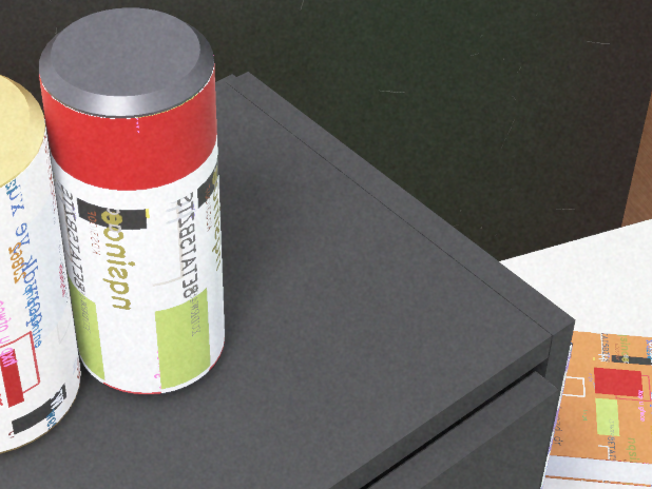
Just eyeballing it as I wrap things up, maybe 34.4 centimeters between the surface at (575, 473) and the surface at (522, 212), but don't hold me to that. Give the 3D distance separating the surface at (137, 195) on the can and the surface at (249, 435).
10.5 centimeters
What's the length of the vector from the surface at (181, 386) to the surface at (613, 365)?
64.8 centimeters
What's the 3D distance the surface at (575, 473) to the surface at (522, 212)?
65.4 centimeters
